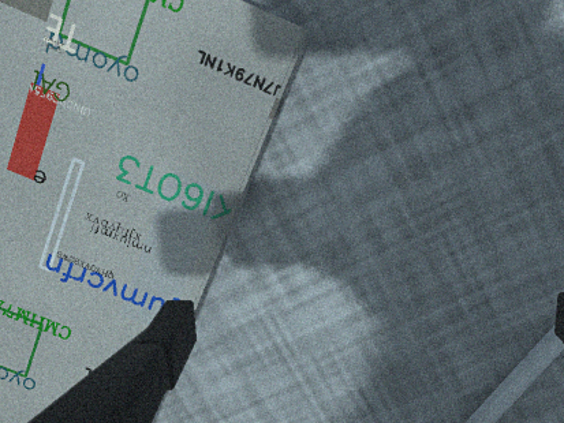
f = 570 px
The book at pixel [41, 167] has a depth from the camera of 0.15m.
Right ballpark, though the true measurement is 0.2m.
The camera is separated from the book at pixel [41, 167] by 0.2m.
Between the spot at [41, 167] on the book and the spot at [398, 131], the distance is 0.13m.
